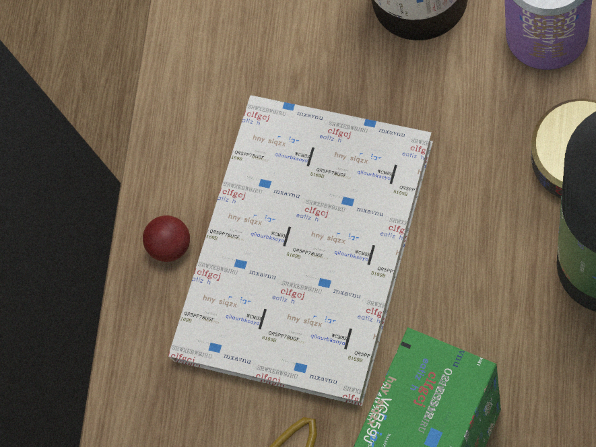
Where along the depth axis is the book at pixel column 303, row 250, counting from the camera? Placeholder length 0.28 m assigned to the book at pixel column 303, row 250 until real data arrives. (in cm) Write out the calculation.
True size ≈ 24.4 cm
Edges: (264, 382), (336, 113)
Size in the image = √((336 - 264)² + (382 - 113)²) = 278 px
Focal length ≈ 1300 px
Depth = focal length × true size / size in the image = 1300 × 24.4 / 278 = 114.1 cm
